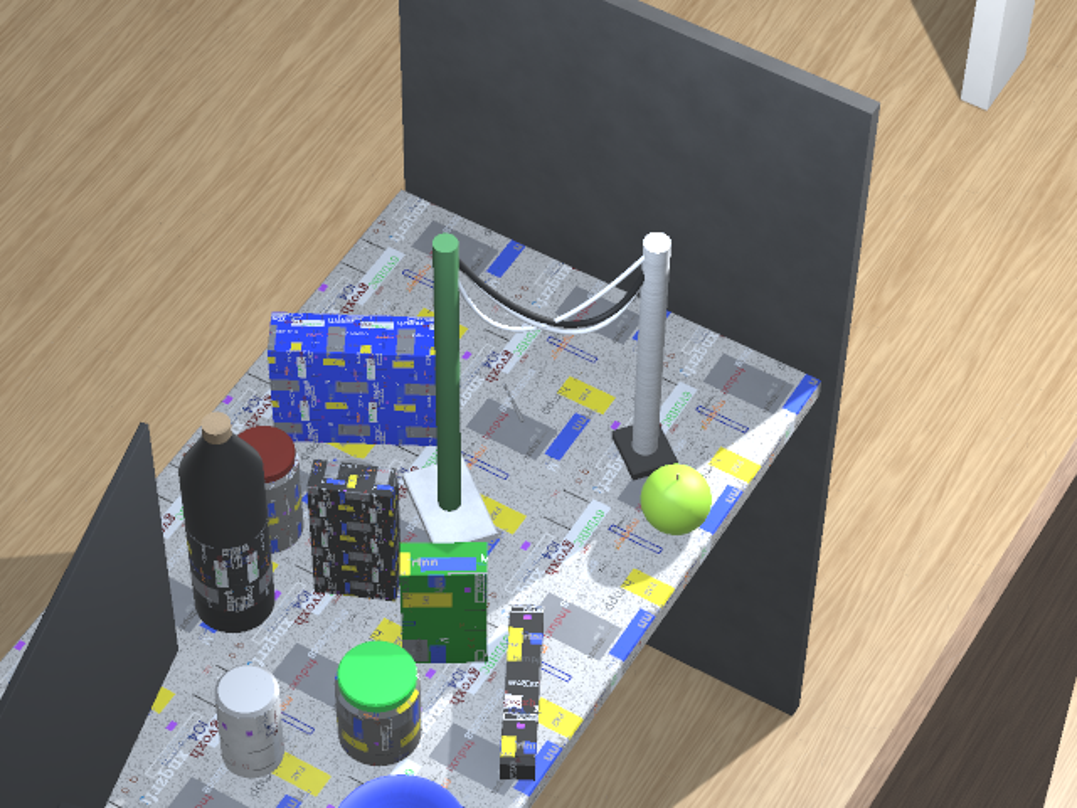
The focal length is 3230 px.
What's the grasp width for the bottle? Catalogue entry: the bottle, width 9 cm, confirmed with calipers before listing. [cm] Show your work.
True size ≈ 9.0 cm (as stated)
No estimate is needed, so the answer is 9.0 cm.
